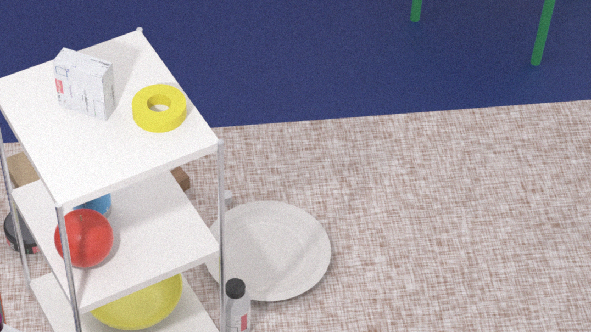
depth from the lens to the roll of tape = 5.4 feet.
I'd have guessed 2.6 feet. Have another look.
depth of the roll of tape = 5.4 feet.
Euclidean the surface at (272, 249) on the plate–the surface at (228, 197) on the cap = 0.4 feet.
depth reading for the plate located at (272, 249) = 7 feet.
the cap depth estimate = 7.1 feet.
